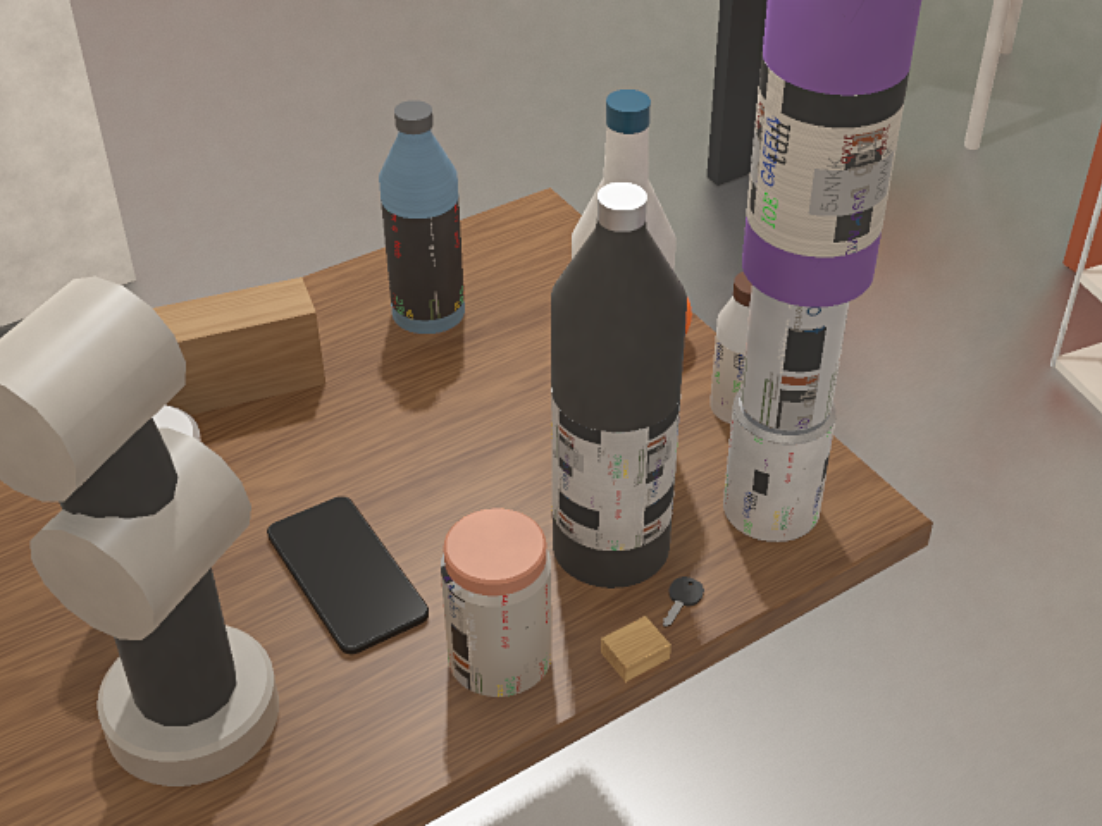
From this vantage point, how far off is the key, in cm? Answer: Approximately 108.7 centimetres
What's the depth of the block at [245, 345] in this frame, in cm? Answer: Approximately 119.4 centimetres
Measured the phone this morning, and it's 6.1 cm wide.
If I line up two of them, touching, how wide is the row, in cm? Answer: 12.2 centimetres
